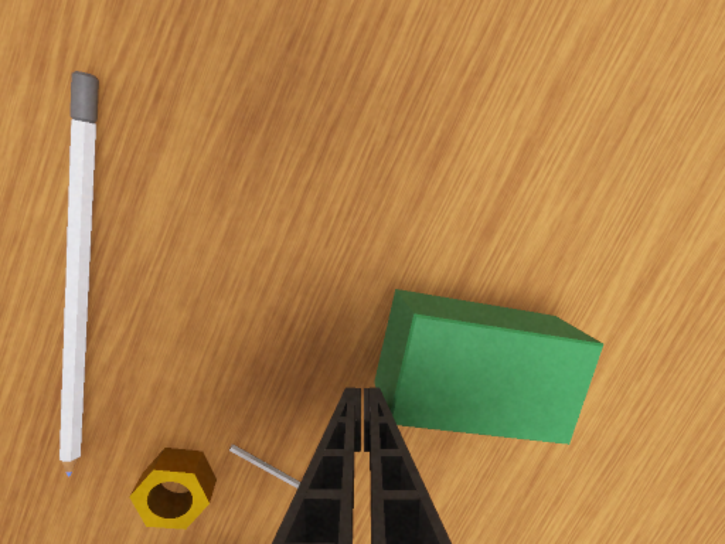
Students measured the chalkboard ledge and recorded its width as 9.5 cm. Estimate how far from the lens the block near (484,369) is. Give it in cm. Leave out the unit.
14.4
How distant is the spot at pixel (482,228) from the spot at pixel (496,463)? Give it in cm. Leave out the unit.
11
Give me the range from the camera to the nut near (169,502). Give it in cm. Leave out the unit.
17
